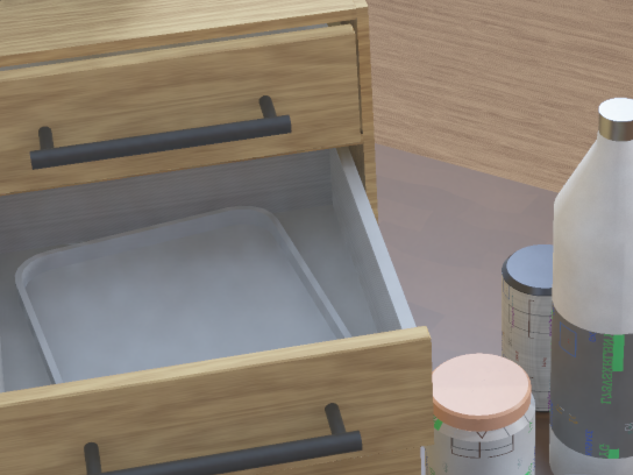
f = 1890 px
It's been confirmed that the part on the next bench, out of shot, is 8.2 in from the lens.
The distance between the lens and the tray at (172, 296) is 46.6 in.
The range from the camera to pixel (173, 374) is 39.5 in.
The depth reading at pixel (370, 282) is 45 in.
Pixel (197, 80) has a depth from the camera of 44.2 in.
